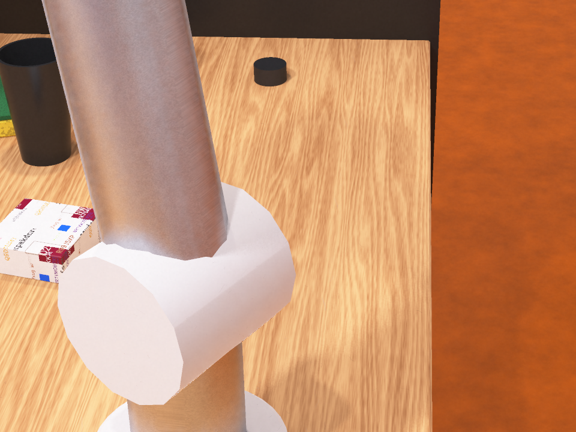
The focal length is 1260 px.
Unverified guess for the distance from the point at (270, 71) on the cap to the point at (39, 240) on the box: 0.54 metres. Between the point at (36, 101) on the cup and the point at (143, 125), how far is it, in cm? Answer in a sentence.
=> Taking depth into account, the point at (36, 101) on the cup and the point at (143, 125) are 52.9 cm apart.
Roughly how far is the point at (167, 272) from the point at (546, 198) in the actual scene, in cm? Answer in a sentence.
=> The segment joining the point at (167, 272) and the point at (546, 198) has a length of 208.3 cm.
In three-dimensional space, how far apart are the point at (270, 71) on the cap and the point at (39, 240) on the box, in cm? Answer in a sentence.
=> Going straight from the point at (270, 71) on the cap to the point at (39, 240) on the box covers 40.1 cm.
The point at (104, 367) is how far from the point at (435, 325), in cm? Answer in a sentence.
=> Measured point to point, the point at (435, 325) and the point at (104, 367) are 160.6 cm apart.
